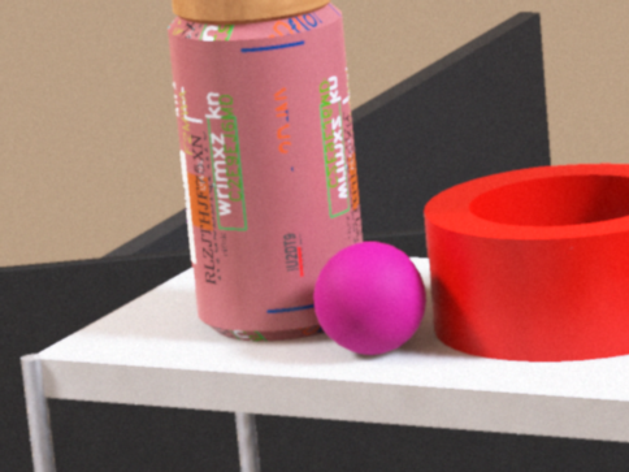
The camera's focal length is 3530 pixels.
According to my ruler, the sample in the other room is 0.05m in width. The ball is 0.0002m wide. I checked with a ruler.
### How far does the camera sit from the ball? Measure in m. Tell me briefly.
Estimated at 1.32m.

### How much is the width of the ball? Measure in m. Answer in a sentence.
About 0.04m, going by the photo. Is 0.0002m a typo?

